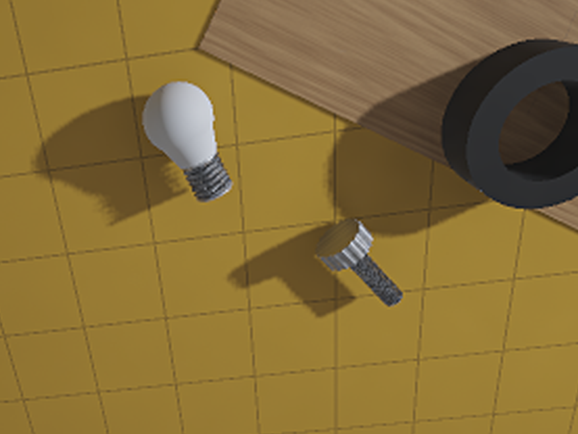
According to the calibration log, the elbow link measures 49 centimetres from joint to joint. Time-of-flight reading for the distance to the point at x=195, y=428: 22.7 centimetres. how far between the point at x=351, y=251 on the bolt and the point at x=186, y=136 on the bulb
6.3 centimetres.
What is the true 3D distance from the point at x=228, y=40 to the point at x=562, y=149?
10.3 centimetres.
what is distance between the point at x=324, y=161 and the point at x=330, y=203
1.4 centimetres.
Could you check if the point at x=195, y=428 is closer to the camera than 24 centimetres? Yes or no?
Yes.
